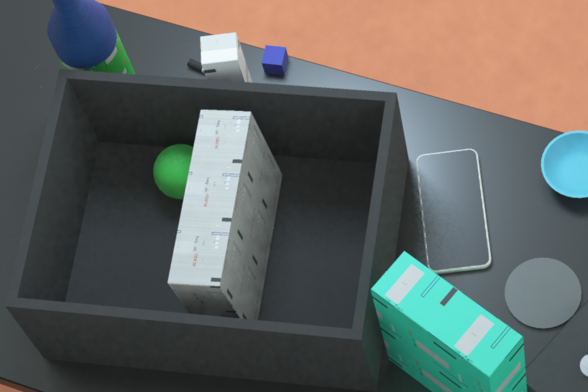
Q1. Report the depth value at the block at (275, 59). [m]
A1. 2.31 m

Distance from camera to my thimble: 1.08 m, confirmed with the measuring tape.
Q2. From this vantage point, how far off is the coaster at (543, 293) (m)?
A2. 2.15 m

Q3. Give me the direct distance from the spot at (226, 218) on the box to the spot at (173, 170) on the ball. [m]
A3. 0.18 m

